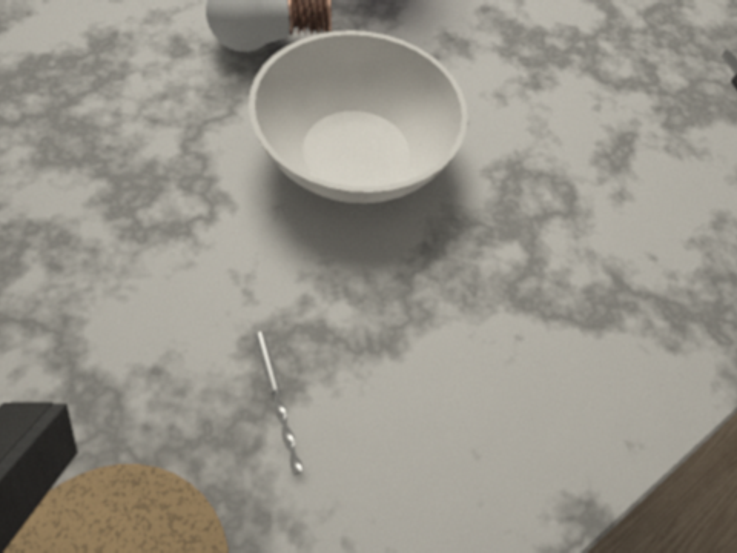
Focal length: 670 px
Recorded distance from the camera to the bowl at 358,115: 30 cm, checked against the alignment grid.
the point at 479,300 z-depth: 26 cm
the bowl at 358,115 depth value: 30 cm
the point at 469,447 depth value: 23 cm
